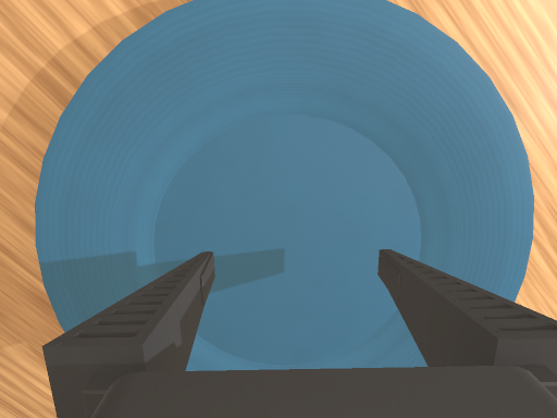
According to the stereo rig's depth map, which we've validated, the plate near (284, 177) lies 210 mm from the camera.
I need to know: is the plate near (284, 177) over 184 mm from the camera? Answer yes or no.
yes
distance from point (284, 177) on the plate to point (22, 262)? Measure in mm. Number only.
180
